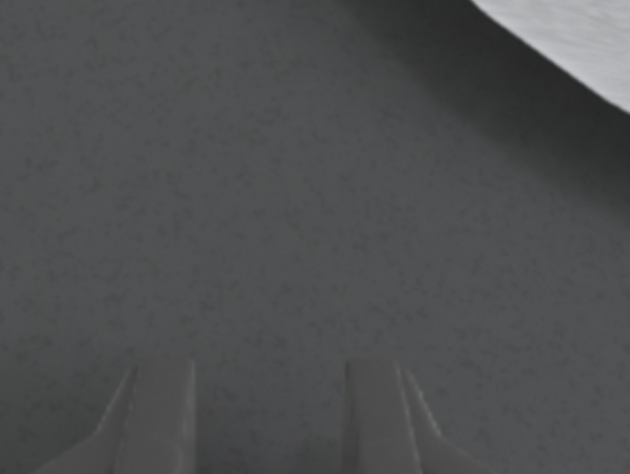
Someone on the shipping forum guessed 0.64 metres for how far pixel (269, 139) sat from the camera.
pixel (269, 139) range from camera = 0.181 metres
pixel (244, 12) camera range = 0.189 metres
